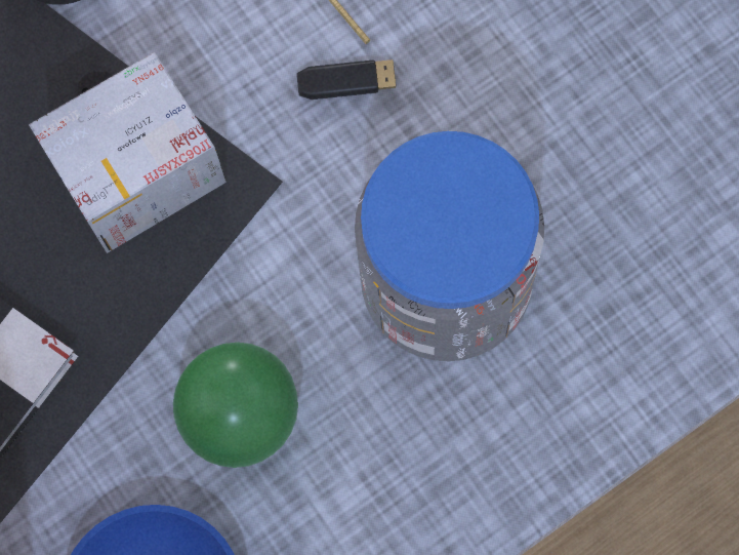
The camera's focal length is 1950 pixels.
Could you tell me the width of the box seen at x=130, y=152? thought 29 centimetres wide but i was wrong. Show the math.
Depth ≈ 89.3 cm
Opposite edges: (68, 188), (193, 114)
Span in the image = √((193 - 68)² + (188 - 114)²) = 145 px
True span = depth · span in the image / focal length = 89.3 · 145 / 1950 = 6.6 cm
